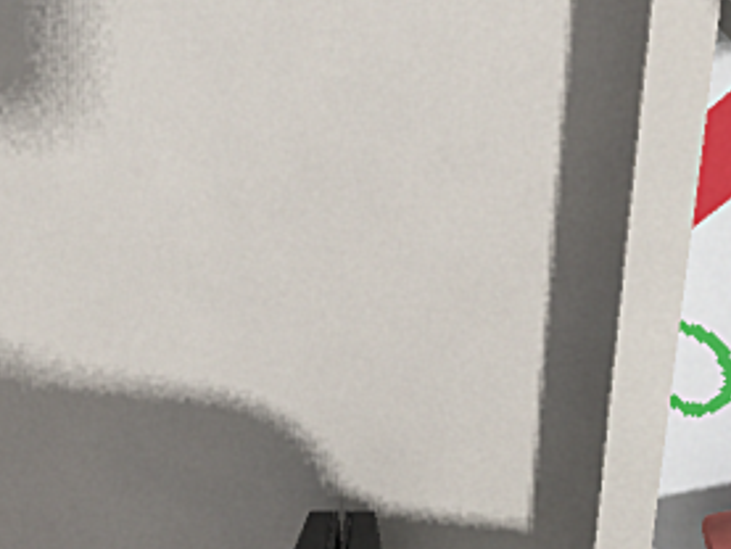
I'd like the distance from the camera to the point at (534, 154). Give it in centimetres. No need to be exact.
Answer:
about 12 centimetres
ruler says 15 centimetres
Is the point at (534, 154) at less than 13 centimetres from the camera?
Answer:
nope
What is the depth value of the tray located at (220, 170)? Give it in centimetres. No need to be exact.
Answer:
about 17 centimetres
